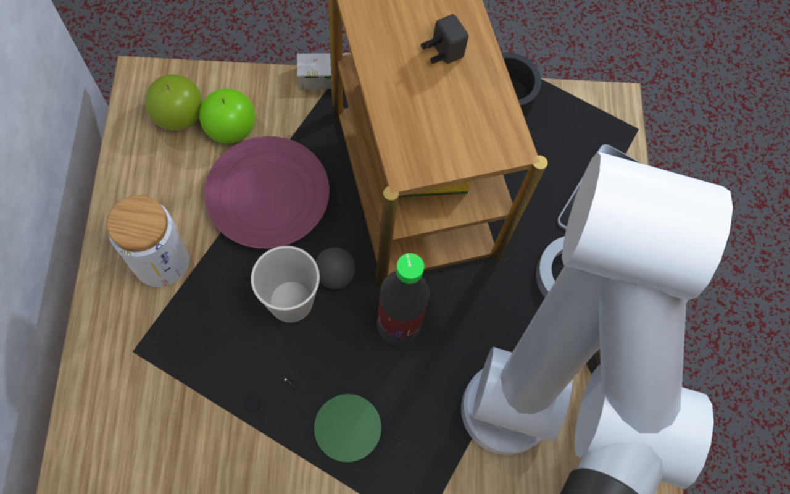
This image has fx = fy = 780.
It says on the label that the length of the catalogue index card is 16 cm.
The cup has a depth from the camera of 109 cm.
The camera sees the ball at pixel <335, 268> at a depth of 104.8 cm.
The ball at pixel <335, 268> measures 4.8 cm across.
